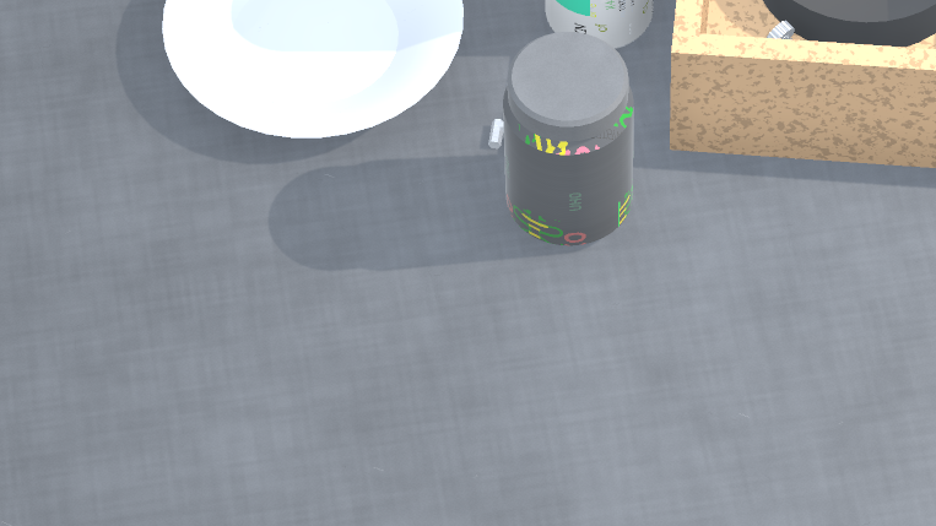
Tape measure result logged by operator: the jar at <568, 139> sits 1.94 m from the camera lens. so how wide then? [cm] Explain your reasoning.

Distance = 194.0 cm (from the question)
Edge pixels: (504, 138), (632, 138)
Span in the image = 632 - 504 = 128 px
Focal length ≈ 4220 px
Real span = distance × span in the image / focal length = 194.0 × 128 / 4220 = 5.9 cm
